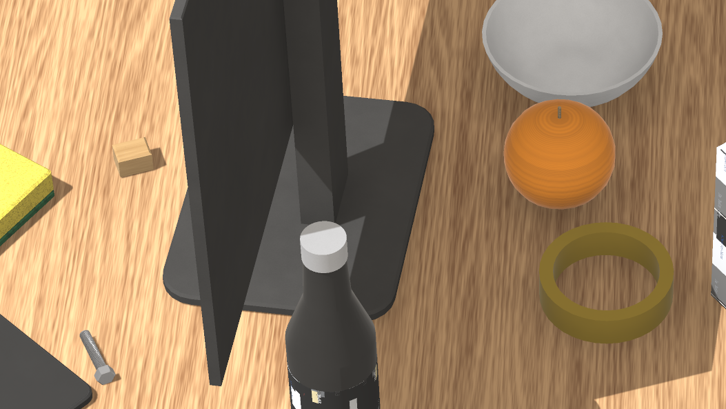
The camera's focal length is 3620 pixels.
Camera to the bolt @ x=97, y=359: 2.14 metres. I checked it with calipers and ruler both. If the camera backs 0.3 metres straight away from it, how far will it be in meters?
2.44
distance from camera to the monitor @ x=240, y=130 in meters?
1.99
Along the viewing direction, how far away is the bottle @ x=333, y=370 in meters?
1.99
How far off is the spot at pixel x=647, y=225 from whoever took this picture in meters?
2.21
